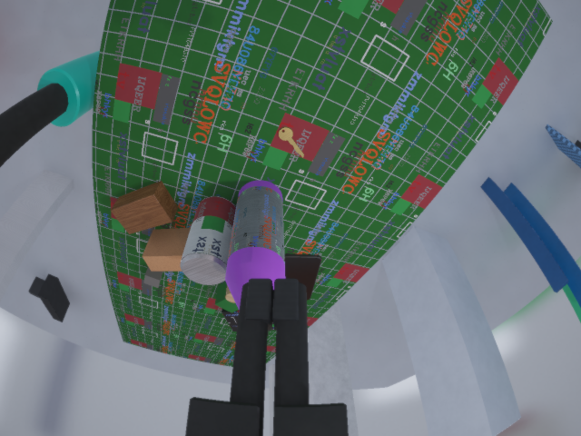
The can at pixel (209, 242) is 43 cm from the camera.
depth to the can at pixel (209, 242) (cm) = 43
